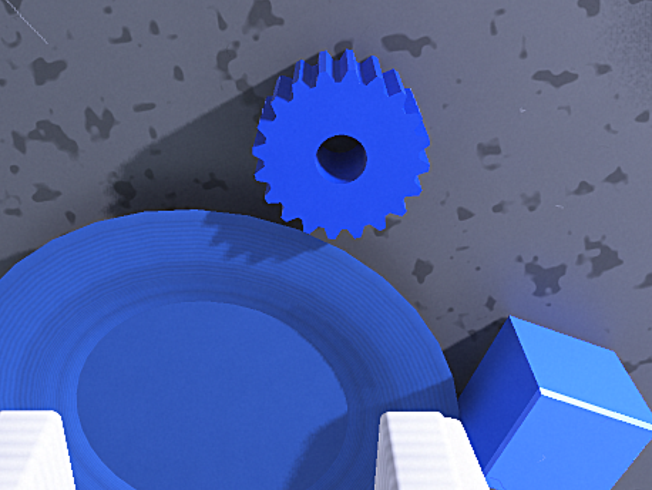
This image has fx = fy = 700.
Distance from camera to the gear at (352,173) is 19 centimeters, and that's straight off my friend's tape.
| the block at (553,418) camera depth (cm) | 20.1 |
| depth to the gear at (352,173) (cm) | 19 |
